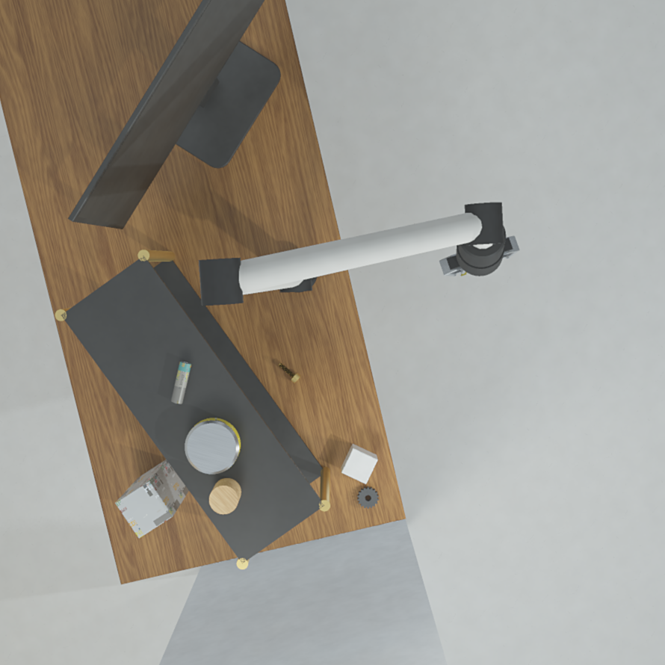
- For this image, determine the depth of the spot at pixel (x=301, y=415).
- 1.94 m
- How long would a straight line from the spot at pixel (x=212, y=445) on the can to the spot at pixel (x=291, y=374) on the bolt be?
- 0.32 m
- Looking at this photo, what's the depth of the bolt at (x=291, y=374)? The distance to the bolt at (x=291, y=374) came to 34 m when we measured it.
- I think there's been a mix-up: it looks like 1.92 m, not 34 m.
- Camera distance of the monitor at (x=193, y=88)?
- 1.67 m
